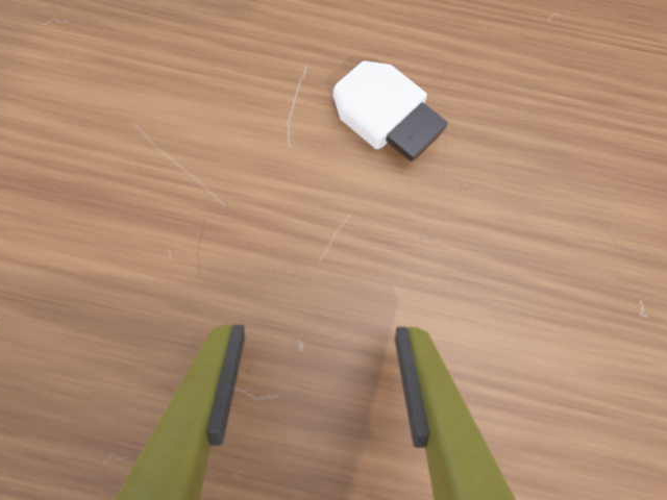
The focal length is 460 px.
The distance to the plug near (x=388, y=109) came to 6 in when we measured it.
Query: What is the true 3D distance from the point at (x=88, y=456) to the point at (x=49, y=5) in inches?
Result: ~6.2 in
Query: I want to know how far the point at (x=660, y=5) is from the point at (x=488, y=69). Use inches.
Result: ~3.2 in
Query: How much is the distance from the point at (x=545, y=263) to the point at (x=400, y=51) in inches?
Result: ~3.6 in
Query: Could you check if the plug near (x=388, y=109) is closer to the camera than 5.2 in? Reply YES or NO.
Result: NO
